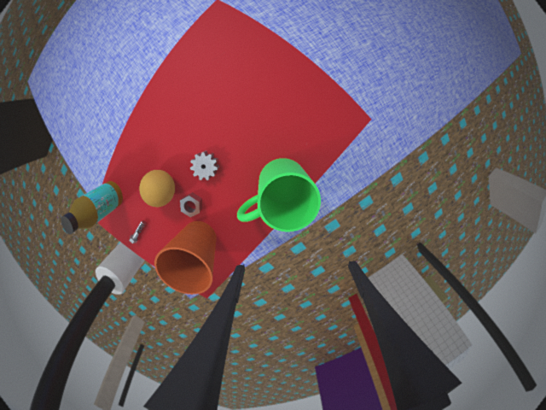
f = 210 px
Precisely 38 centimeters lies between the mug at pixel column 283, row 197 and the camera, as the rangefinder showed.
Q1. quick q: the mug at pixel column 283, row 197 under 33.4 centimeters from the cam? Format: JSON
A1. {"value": false}

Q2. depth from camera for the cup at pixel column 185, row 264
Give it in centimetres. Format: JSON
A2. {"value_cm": 37.1}

